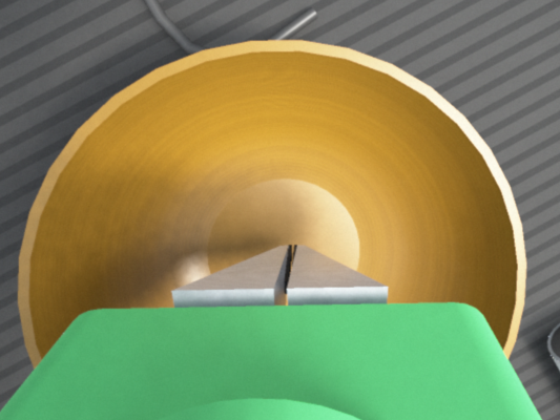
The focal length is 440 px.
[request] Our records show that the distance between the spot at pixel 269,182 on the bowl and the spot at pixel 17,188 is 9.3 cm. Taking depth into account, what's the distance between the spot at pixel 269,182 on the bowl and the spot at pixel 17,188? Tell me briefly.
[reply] 9.3 cm
